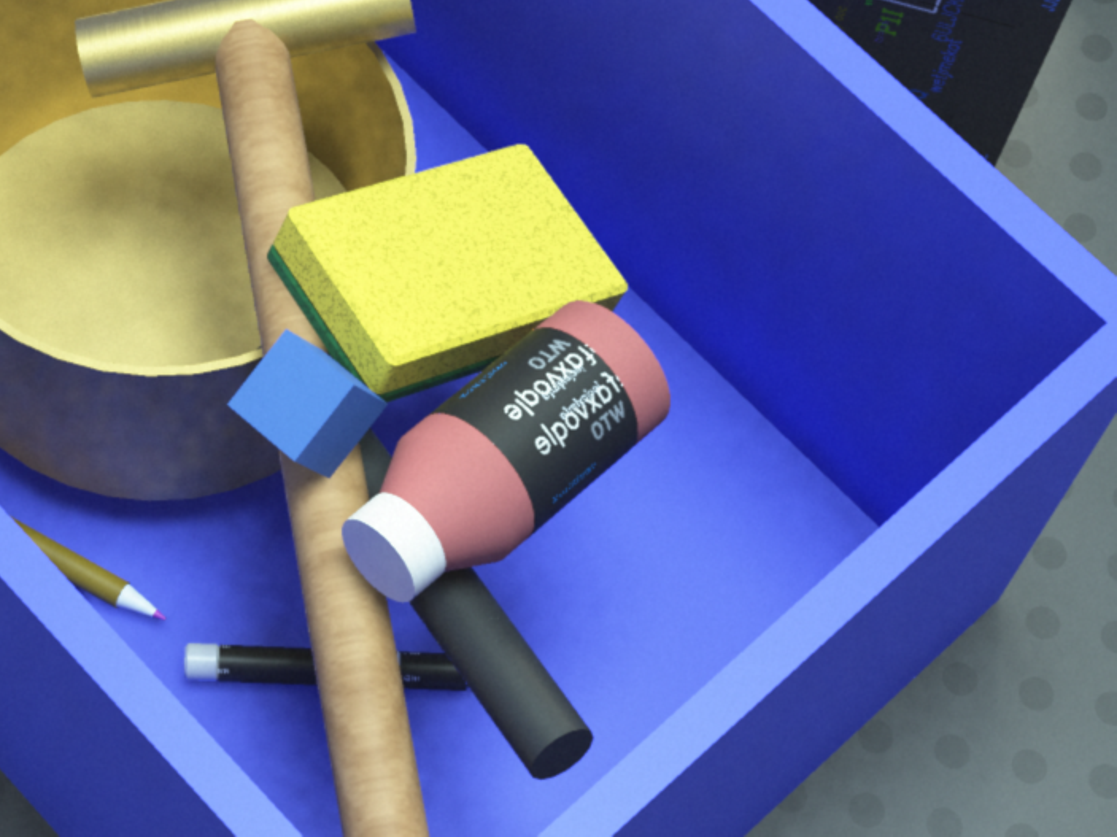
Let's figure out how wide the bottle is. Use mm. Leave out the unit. 46
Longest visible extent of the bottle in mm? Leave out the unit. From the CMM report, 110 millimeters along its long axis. 110
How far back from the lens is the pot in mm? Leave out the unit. 1103
